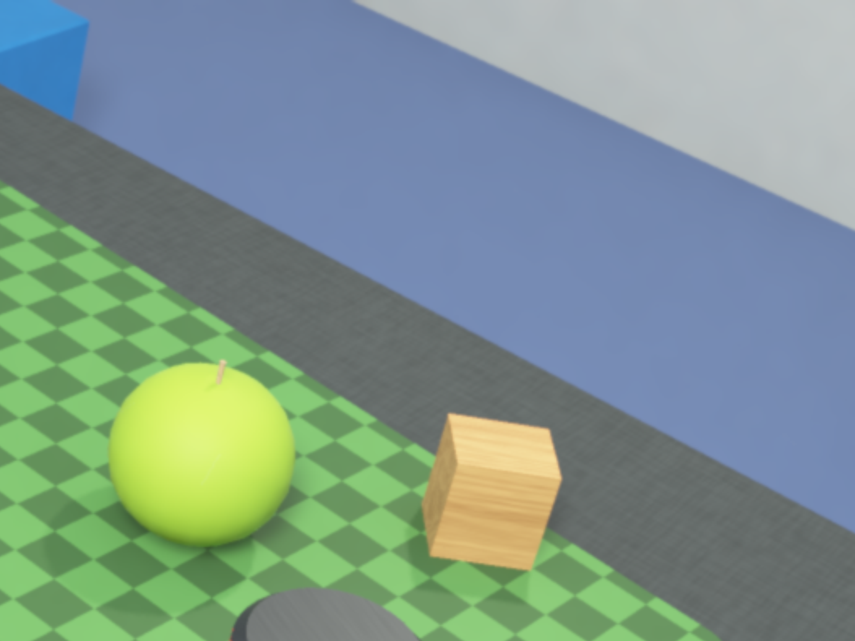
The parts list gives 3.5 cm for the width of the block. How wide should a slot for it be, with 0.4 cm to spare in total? 3.9 cm.
